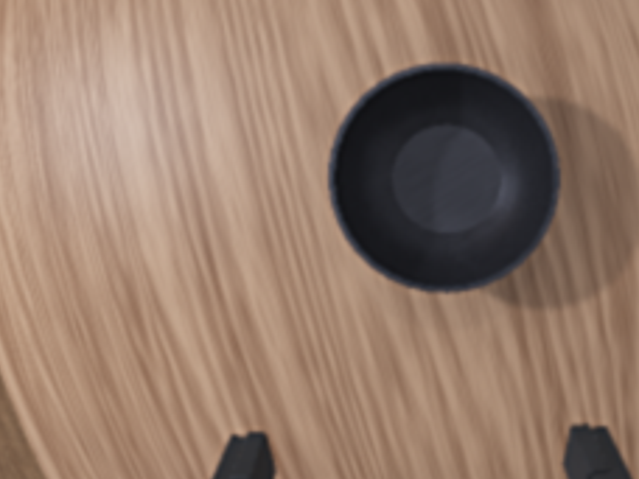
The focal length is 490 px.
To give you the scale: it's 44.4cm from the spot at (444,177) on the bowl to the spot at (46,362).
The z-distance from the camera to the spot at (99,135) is 41.5cm.
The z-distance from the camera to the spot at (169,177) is 39.5cm.
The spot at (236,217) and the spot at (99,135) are 16.2cm apart.
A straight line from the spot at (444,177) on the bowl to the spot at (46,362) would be 44.4cm long.
